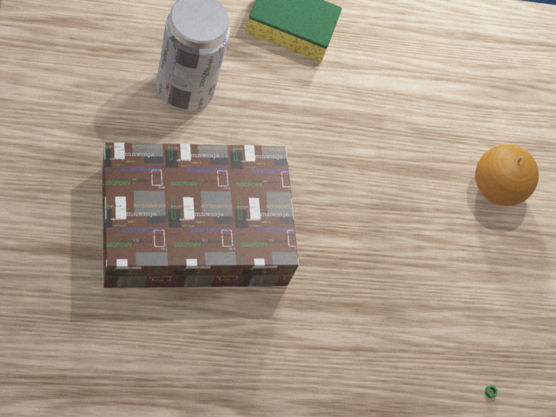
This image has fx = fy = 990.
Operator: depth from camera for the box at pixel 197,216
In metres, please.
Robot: 1.117 metres
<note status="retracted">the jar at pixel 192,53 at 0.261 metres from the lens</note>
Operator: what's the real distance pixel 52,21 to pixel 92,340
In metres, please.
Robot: 0.432 metres
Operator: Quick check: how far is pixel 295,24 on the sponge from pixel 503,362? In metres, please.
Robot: 0.505 metres
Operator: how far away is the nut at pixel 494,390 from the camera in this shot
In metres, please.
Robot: 1.16 metres
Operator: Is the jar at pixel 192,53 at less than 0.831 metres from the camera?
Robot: no
